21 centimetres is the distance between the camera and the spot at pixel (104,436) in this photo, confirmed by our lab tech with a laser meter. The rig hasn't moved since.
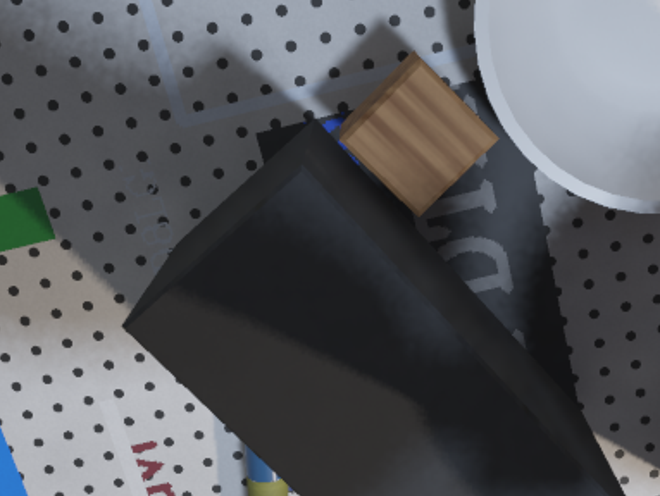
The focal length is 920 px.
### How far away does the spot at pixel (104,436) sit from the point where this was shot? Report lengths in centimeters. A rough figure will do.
21

